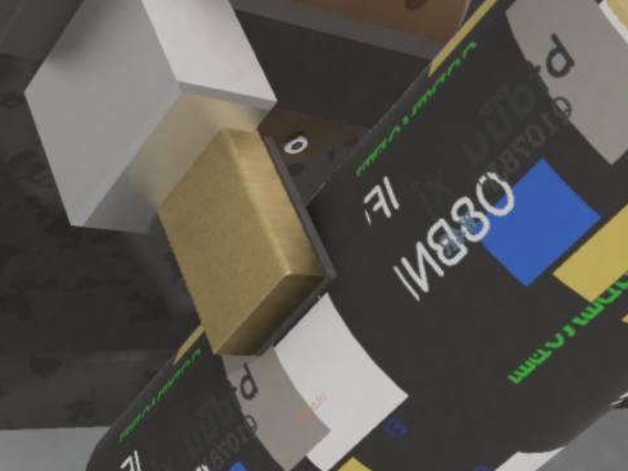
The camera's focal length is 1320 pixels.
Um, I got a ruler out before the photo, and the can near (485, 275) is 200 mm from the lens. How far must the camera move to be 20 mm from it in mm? 180
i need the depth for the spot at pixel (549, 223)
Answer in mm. 192
